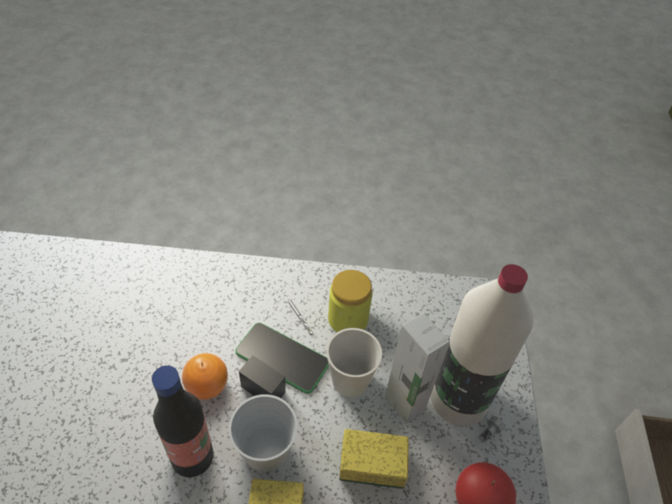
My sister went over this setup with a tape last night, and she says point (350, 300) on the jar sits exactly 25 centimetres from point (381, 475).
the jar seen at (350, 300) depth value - 90.9 centimetres
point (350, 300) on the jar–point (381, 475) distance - 25 centimetres
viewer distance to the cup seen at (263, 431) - 87.1 centimetres
